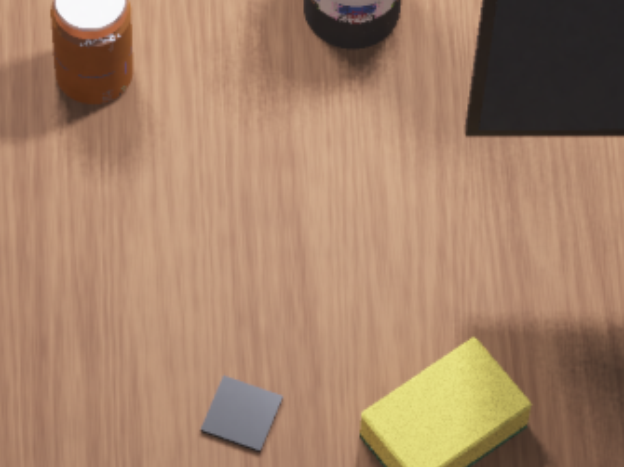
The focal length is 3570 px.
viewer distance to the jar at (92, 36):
2.65 m
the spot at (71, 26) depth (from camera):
2.65 m
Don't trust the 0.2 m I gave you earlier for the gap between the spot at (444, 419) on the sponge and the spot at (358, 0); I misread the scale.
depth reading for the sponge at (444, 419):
2.59 m
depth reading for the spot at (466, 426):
2.58 m
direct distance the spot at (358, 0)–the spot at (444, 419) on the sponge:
0.34 m
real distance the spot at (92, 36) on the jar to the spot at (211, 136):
0.14 m
